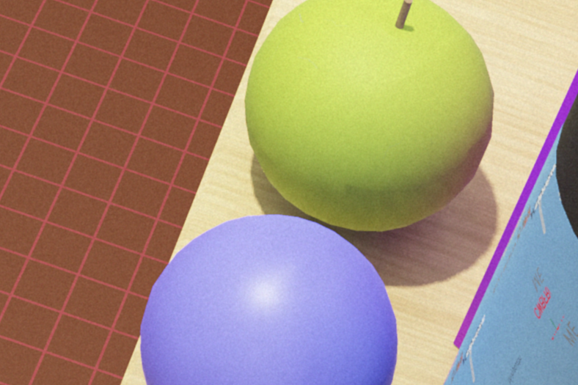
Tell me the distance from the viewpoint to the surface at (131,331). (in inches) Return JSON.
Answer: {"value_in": 71.2}
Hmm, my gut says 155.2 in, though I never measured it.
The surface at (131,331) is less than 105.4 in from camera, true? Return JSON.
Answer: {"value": true}
